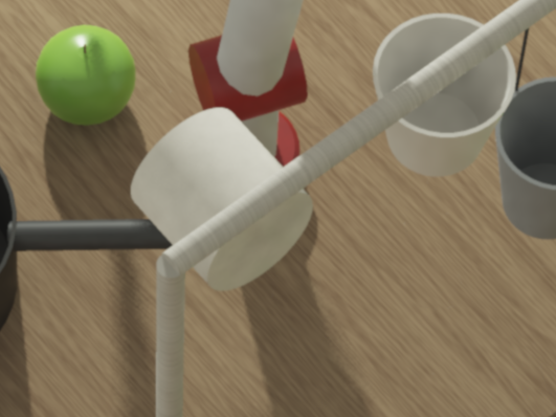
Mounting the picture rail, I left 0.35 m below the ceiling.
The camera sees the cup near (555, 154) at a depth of 2.42 m.
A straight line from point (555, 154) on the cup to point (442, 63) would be 0.22 m long.
